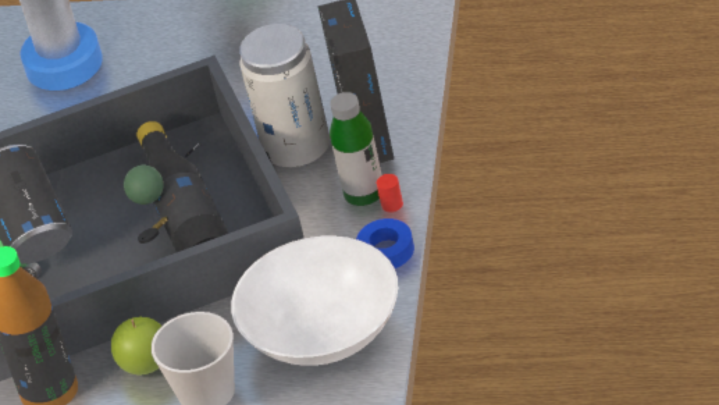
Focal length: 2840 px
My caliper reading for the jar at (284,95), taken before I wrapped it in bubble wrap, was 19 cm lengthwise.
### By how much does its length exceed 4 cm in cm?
15 cm

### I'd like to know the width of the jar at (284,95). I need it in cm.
approx. 9 cm

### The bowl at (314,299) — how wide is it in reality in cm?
approx. 20 cm

